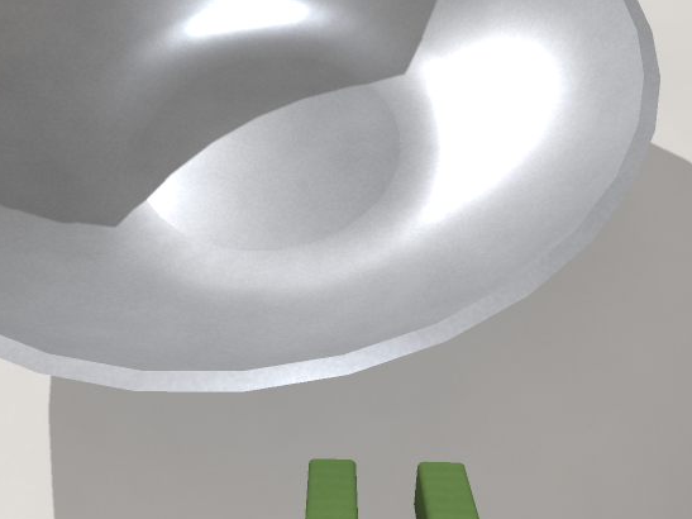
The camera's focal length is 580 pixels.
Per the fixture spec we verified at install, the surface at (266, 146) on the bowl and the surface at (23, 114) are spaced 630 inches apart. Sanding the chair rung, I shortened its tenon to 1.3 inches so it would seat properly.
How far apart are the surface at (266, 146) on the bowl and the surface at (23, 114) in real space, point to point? I think there's been a mix-up: it looks like 2.5 inches, not 630 inches.
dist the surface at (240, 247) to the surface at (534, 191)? ~2.7 inches
